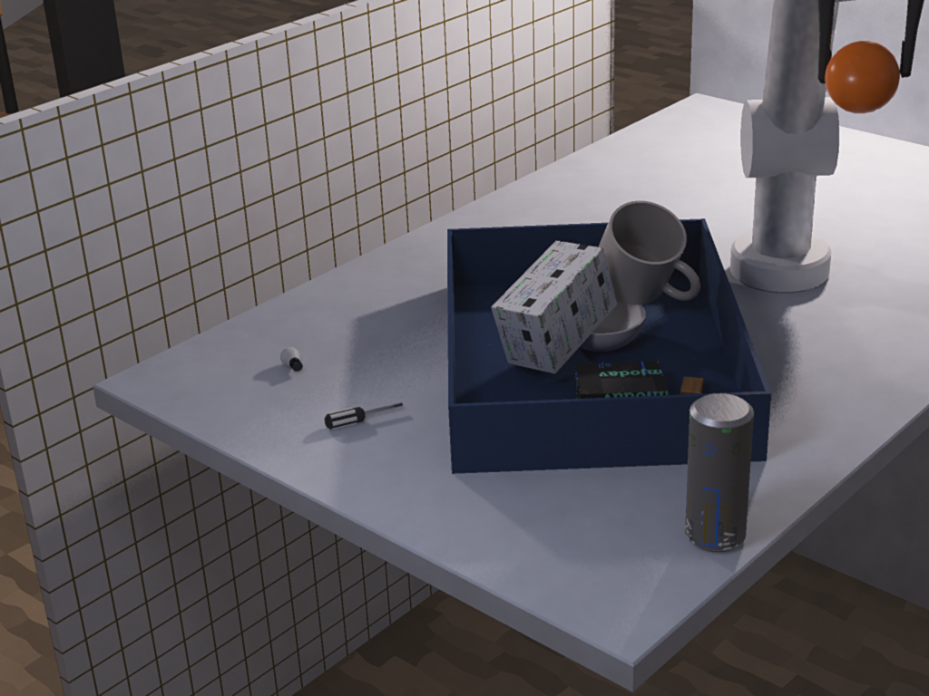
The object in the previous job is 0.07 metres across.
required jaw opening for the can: 0.05 metres
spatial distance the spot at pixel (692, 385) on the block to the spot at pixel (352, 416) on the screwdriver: 0.35 metres
